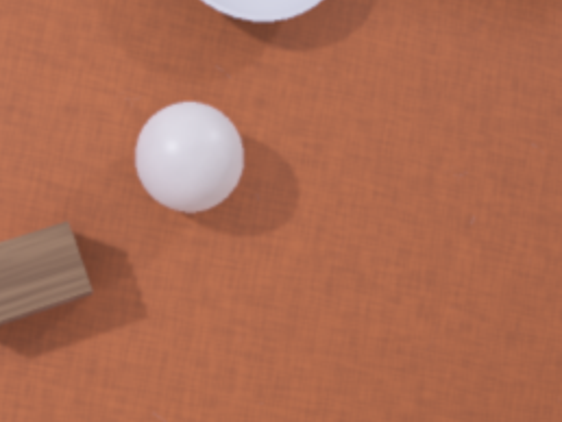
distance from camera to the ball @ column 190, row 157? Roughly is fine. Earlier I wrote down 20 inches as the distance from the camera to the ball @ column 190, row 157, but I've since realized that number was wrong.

16 inches.

